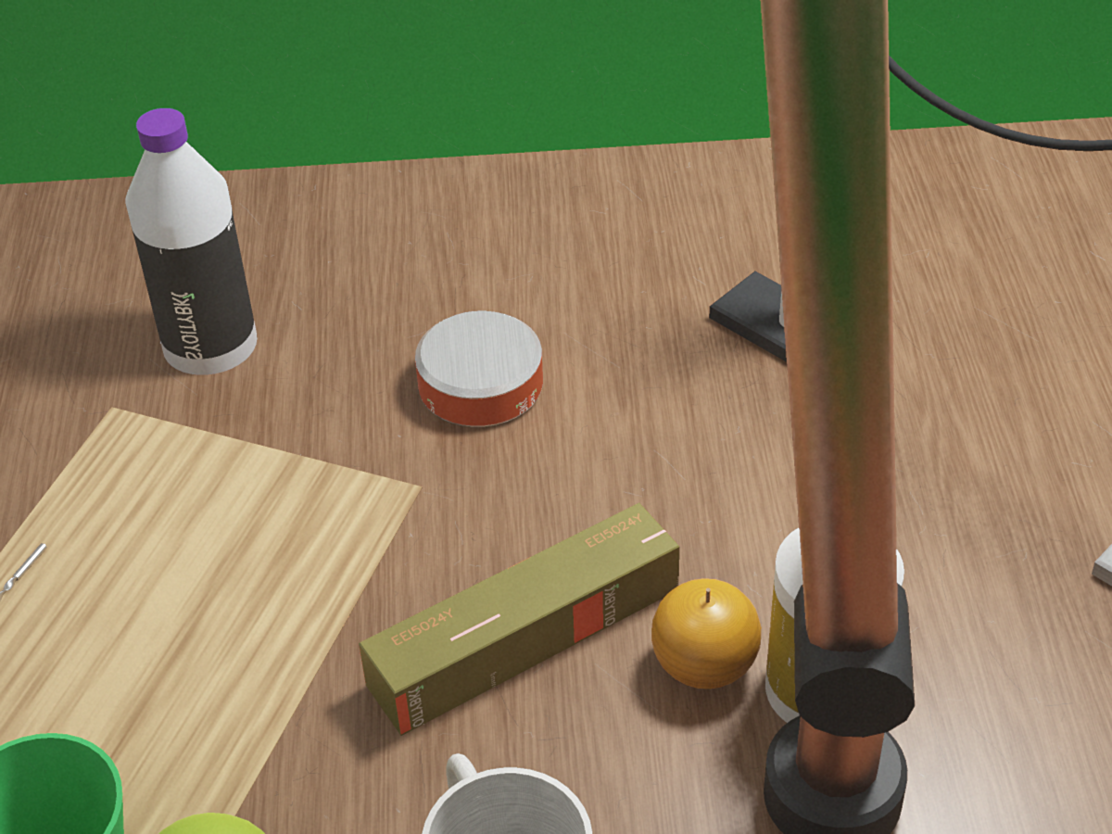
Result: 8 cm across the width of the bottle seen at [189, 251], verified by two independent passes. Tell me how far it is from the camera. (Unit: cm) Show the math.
Physical span ≈ 8.0 cm (given)
Edges: (138, 253), (236, 228)
Span in pixels = √((236 - 138)² + (253 - 228)²) = 101 px
Focal length ≈ 1800 px
Depth = focal length · physical span / span in pixels = 1800 · 8.0 / 101 = 142.6 cm
